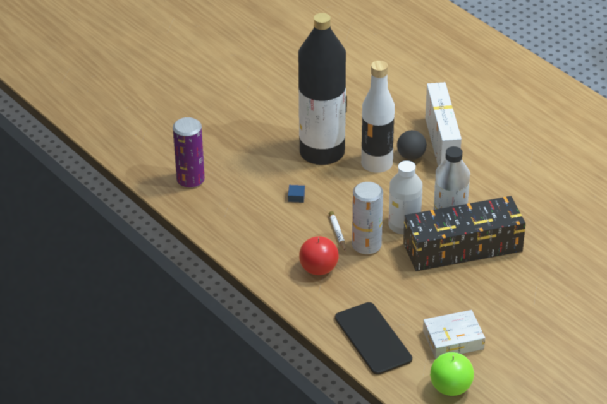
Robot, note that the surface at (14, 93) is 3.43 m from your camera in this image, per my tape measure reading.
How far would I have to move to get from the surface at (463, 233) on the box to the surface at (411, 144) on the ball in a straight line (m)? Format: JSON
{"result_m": 0.28}

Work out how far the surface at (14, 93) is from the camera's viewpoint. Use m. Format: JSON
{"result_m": 3.43}

